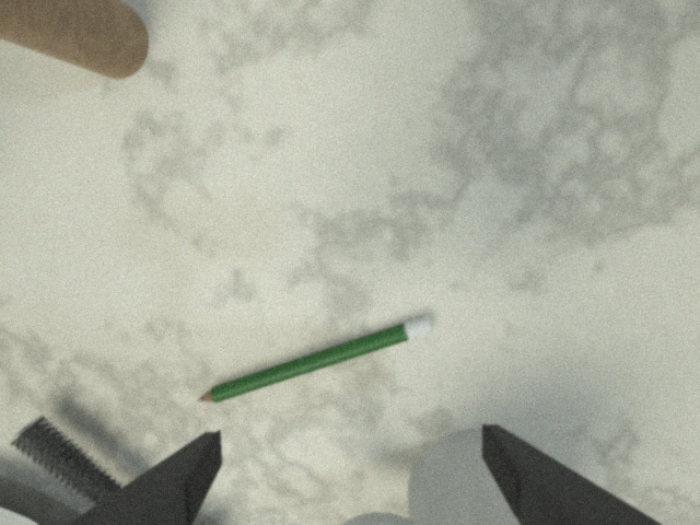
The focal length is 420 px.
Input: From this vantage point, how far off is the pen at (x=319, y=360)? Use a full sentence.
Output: Seen from the camera, the pen at (x=319, y=360) lies at a depth of 17.2 centimetres.
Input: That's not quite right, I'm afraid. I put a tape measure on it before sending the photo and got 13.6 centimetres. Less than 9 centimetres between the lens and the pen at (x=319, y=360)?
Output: no
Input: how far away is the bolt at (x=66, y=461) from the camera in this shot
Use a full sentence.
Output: The camera sees the bolt at (x=66, y=461) at a depth of 14.4 centimetres.
